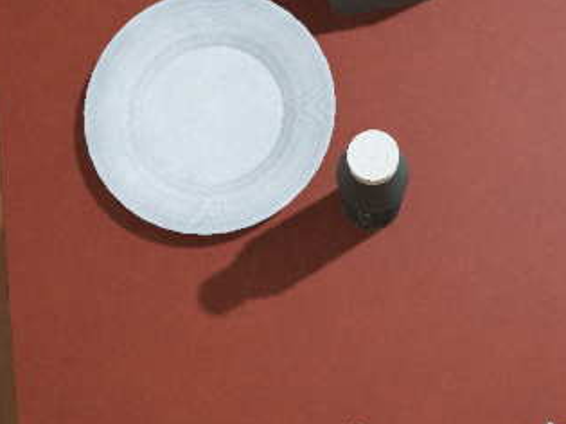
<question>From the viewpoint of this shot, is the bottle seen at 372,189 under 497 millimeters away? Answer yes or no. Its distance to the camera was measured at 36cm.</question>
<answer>yes</answer>
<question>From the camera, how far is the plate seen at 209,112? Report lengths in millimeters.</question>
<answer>508</answer>
